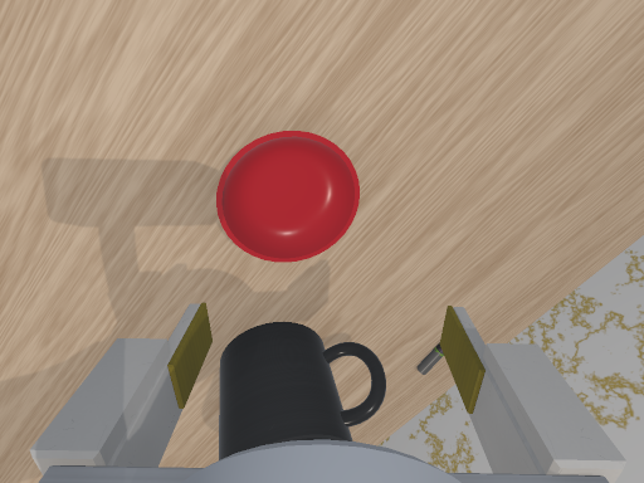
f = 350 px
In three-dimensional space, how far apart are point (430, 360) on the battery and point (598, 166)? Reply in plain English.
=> The direct distance between point (430, 360) on the battery and point (598, 166) works out to 206 millimetres.
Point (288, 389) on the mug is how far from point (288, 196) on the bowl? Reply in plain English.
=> The 3D distance between point (288, 196) on the bowl and point (288, 389) on the mug comes to 118 millimetres.
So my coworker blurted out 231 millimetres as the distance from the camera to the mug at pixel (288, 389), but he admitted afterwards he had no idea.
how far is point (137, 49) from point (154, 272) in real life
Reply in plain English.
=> In the real scene, point (154, 272) and point (137, 49) are separated by 123 millimetres, point to point.
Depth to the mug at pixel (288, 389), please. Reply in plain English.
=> Seen from the camera, the mug at pixel (288, 389) lies at a depth of 214 millimetres.
